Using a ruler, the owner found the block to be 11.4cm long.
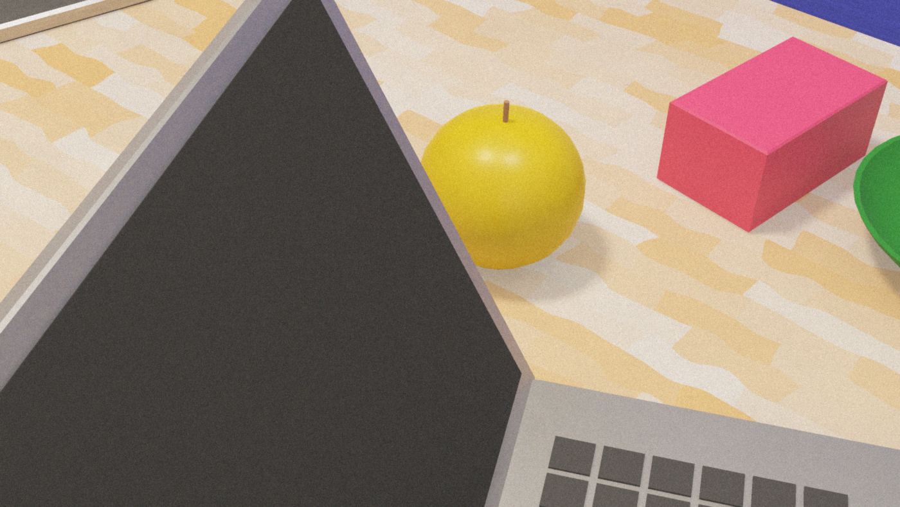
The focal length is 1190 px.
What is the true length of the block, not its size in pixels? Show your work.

Physical size ~ 11.4 cm (given)
There's nothing to calculate: the length is 11.4 cm.
